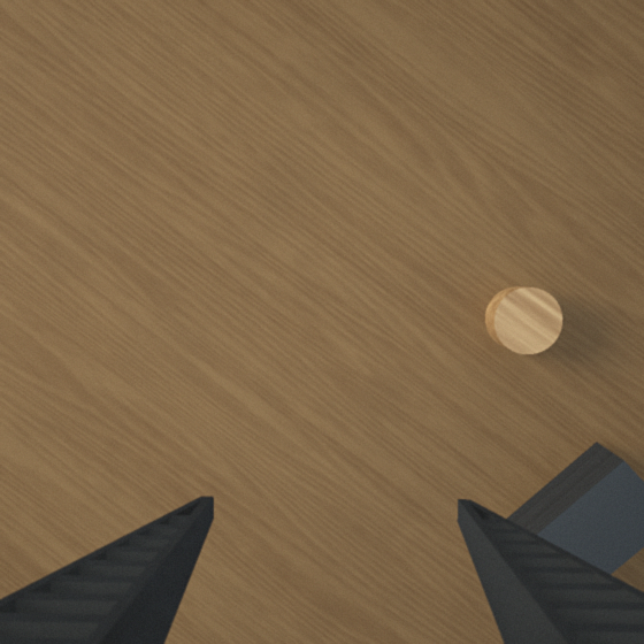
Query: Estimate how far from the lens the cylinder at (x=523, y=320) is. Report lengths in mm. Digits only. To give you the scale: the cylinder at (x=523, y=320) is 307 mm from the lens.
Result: 307
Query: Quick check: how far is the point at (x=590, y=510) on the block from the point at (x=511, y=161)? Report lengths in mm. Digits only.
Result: 187
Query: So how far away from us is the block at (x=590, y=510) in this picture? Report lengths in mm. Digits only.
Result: 300
